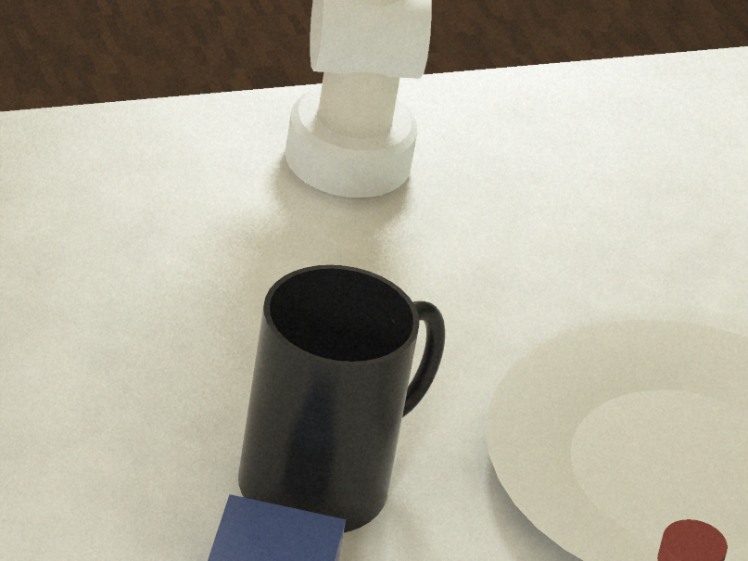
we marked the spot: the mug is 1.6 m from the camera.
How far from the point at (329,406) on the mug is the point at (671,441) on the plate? 0.23 m.
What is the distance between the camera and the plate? 1.75 m.
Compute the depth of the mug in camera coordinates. 1.6 m.
